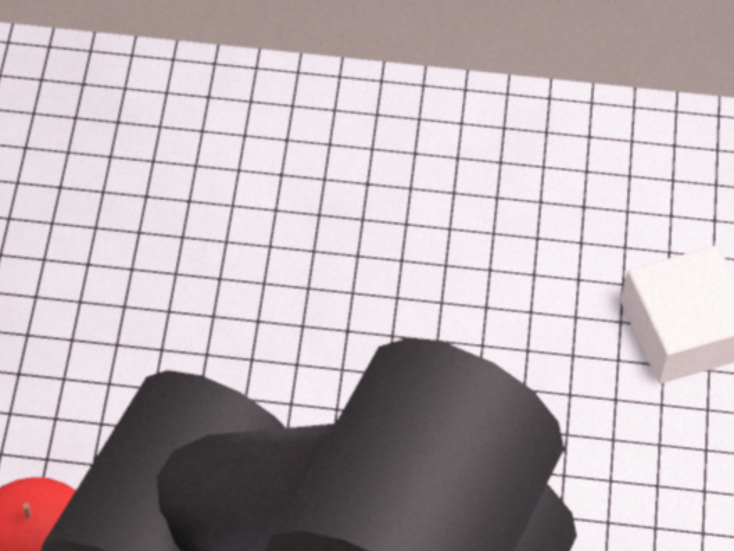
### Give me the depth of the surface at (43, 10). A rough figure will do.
226 cm.

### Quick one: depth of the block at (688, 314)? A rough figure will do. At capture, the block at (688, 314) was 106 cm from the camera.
106 cm.

